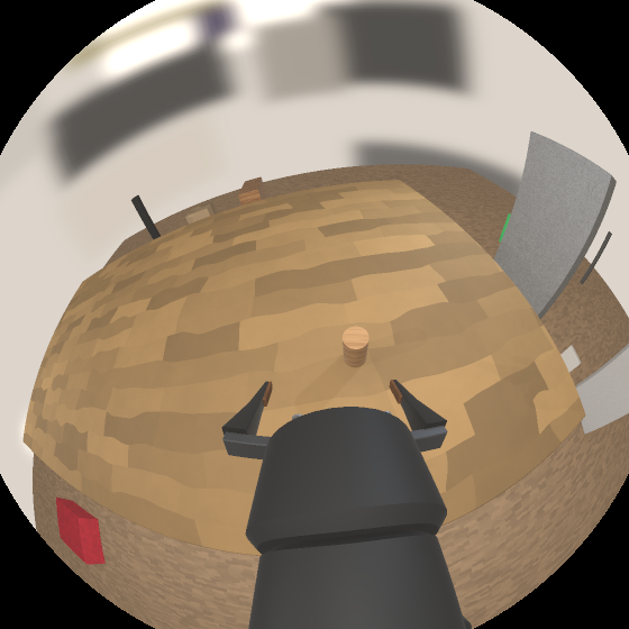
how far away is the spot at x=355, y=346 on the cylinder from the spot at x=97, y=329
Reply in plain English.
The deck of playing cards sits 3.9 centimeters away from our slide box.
It's about 68.9 centimeters.
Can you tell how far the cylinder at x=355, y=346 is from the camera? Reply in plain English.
The camera is 23.1 centimeters from the cylinder at x=355, y=346.
